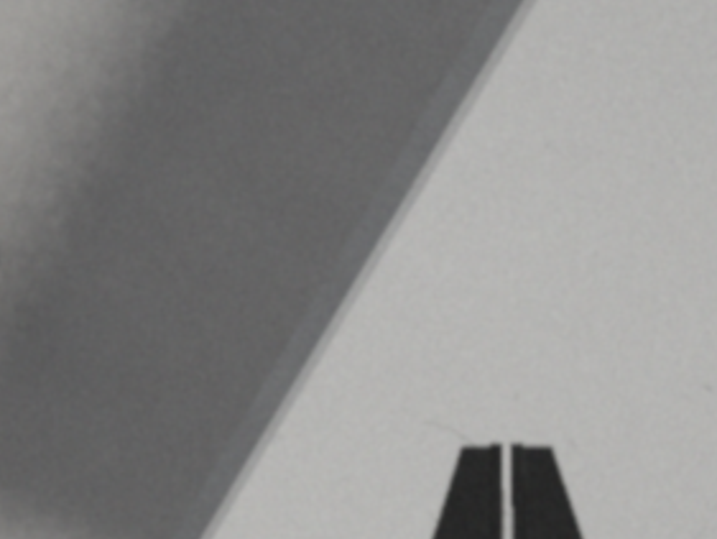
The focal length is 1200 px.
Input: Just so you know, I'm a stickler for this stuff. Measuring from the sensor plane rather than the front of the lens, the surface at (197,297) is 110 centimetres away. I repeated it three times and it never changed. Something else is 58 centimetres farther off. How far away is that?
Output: 168 centimetres.
